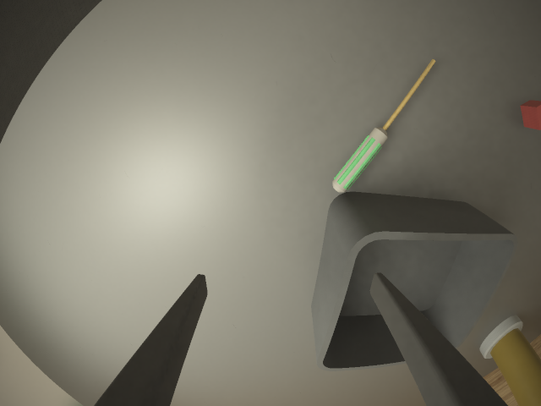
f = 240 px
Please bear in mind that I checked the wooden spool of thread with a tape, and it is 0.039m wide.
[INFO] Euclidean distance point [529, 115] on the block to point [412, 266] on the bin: 0.19m
